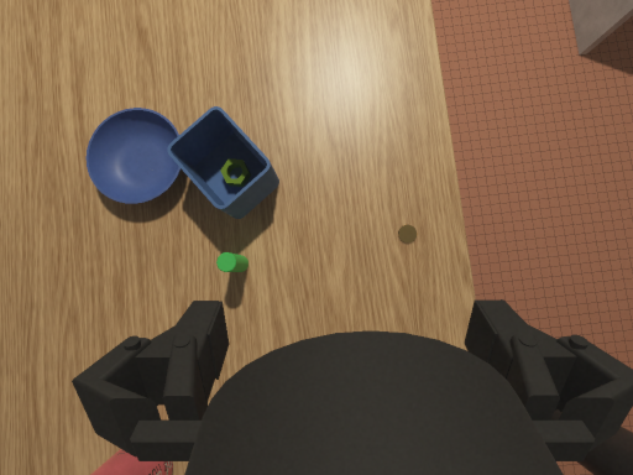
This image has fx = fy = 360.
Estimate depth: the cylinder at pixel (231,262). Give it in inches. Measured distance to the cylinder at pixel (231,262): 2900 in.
That 2900 in doesn't fit this picture. I'd estimate 16.1 in.
